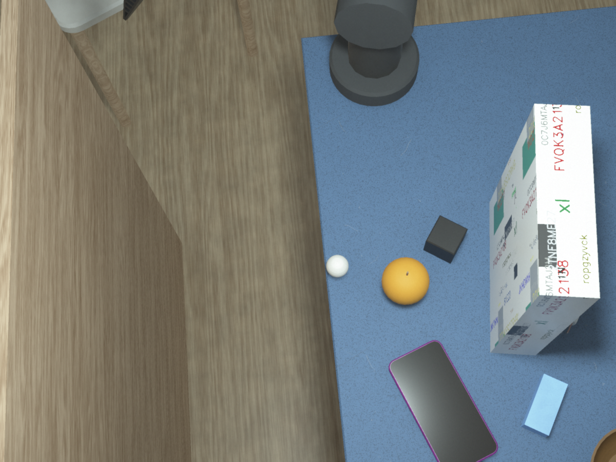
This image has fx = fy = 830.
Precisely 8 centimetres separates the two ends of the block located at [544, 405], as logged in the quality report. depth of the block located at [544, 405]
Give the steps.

True span = 8.0 cm (given)
Endpoints: (534, 432), (554, 379)
Span in pixels = sqrt((554 - 534)**2 + (432 - 379)**2) = 57 px
Distance from the camera = focal length * true span / span in pixels = 830 * 8.0 / 57 = 116.5 cm
